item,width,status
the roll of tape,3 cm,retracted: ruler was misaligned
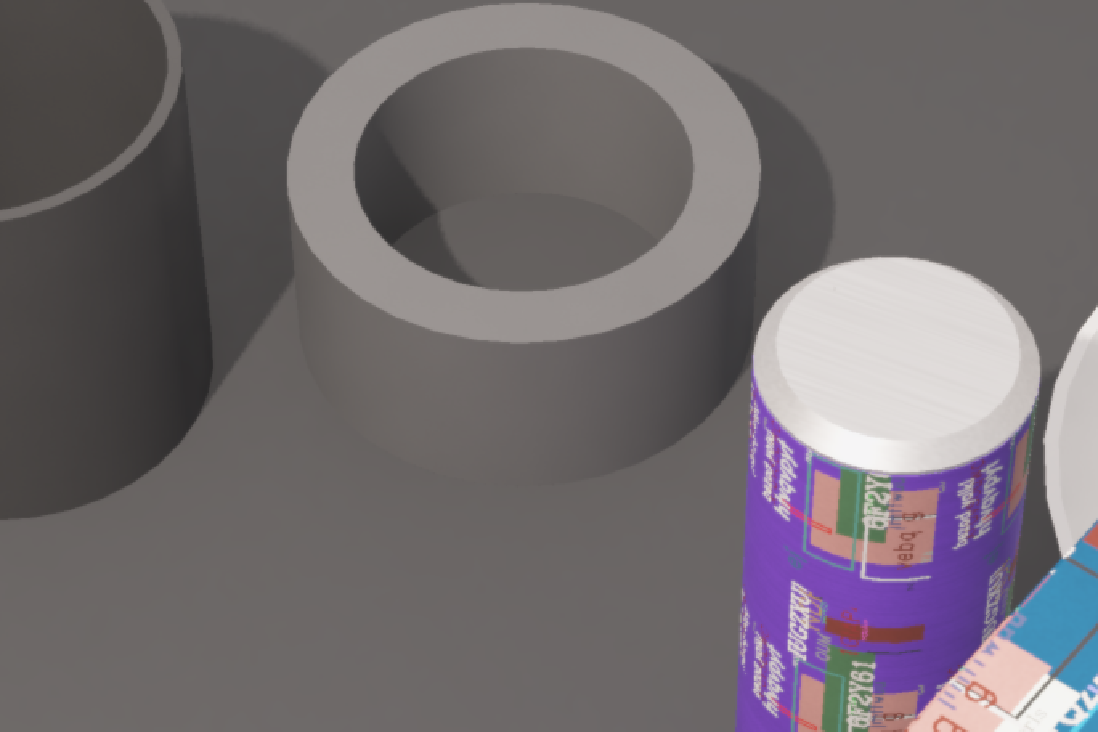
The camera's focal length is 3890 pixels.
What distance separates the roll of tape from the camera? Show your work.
Actual span ≈ 10.2 cm
Edges: (292, 244), (756, 244)
Apparent span = 756 - 292 = 464 px
Distance from the camera = focal length · actual span / apparent span = 3890 · 10.2 / 464 = 85.5 cm
